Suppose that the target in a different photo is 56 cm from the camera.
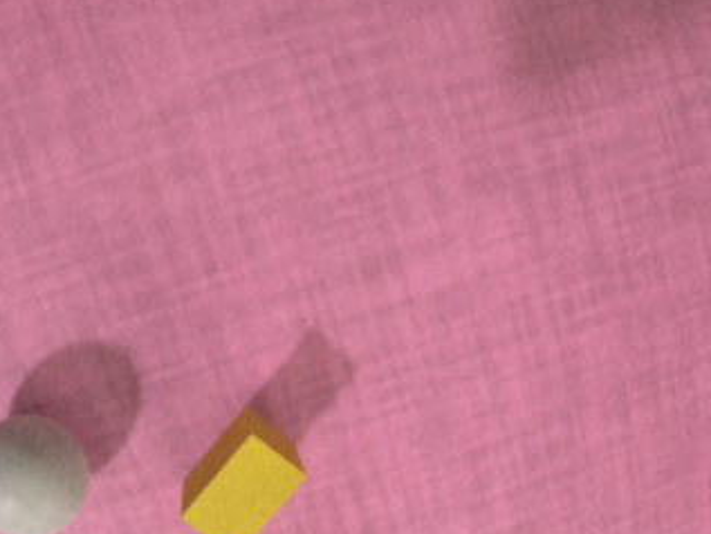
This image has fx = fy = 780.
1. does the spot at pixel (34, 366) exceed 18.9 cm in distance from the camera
Yes
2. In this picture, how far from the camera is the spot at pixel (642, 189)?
27.5 cm
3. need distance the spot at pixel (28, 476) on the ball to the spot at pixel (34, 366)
4.6 cm
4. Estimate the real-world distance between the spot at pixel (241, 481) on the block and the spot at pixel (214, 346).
4.9 cm
